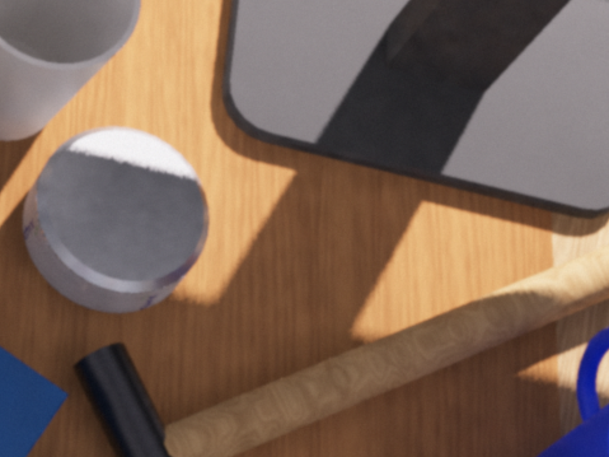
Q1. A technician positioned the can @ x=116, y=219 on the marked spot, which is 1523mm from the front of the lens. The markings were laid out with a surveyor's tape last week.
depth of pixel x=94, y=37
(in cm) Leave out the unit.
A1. 153.6

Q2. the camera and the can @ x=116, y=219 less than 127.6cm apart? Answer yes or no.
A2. no

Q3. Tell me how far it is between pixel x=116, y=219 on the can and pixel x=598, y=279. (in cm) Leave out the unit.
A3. 32.6

